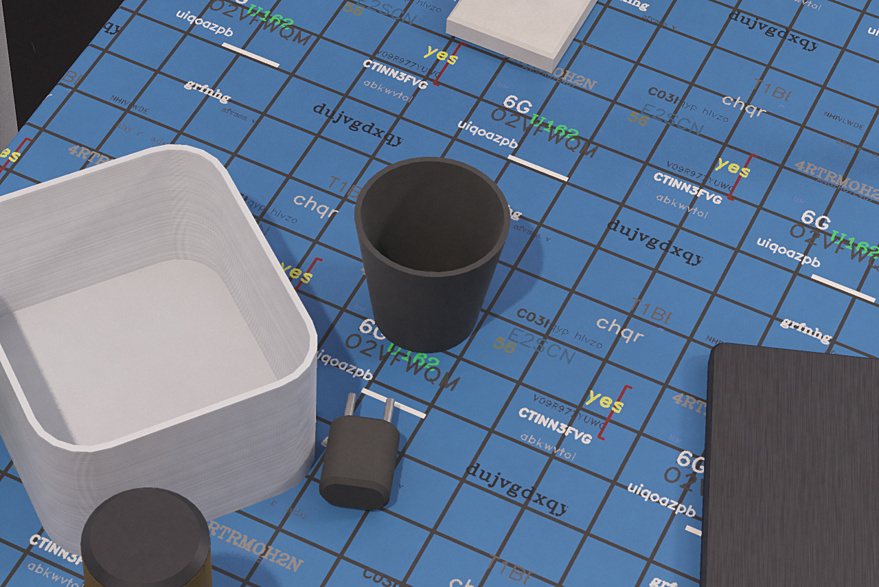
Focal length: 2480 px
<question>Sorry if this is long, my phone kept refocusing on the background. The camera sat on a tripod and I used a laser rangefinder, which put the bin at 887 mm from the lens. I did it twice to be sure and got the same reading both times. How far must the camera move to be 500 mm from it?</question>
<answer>That would be 387 mm.</answer>
